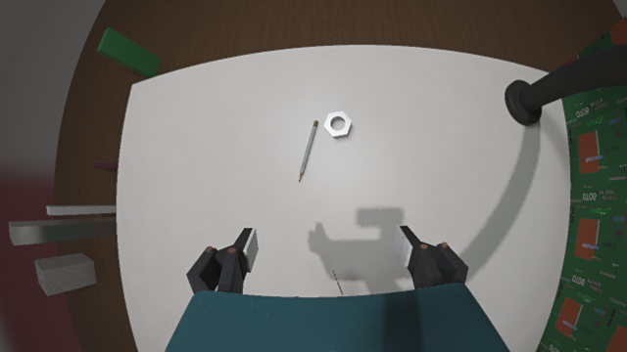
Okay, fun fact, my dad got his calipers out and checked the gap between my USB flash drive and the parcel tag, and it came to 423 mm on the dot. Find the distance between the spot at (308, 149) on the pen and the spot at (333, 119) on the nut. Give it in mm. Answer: 64
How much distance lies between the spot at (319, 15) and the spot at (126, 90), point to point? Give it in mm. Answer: 2013
